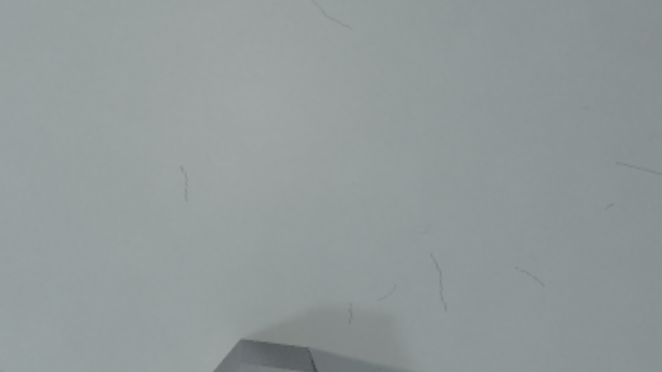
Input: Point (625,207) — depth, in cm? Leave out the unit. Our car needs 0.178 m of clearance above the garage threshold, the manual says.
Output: 23.1
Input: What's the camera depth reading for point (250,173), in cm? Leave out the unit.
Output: 21.7
